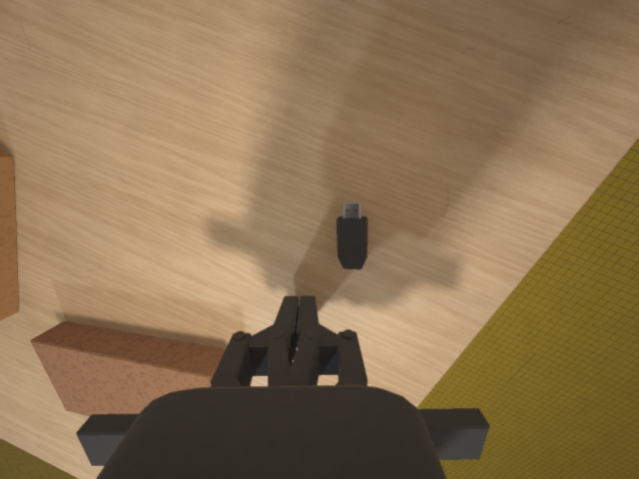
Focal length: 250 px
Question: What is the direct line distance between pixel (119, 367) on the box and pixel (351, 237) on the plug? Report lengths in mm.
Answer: roughly 168 mm

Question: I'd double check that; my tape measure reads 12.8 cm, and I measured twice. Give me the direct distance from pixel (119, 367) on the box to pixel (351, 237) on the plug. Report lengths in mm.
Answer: 128 mm

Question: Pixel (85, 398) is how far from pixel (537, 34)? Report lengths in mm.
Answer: roughly 239 mm

